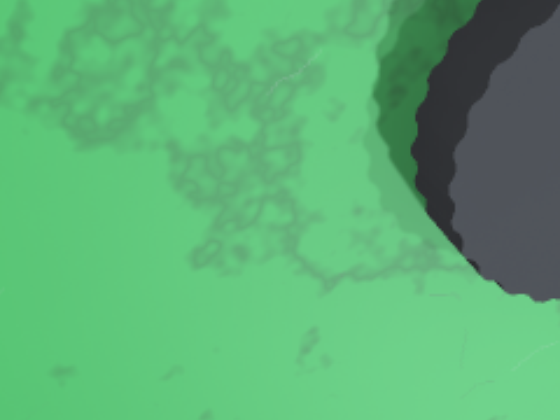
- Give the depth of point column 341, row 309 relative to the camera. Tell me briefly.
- That's 20.7 cm.
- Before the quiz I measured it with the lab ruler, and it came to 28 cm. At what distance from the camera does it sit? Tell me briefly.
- 28 cm, going by the figure you gave.
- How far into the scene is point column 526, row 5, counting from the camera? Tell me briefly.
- 24.2 cm from the camera.
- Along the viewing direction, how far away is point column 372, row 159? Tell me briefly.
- That's 26.1 cm.
